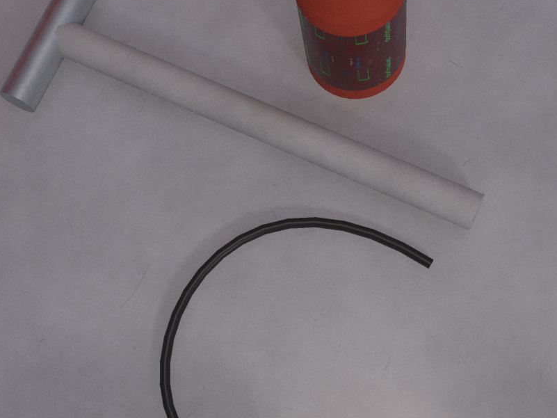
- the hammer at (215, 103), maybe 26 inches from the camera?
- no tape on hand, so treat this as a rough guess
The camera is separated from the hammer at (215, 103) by 31.2 inches.
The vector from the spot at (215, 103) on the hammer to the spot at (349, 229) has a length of 4.8 inches.
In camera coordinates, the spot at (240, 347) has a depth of 30.3 inches.
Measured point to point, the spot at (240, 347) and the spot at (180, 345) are 1.5 inches apart.
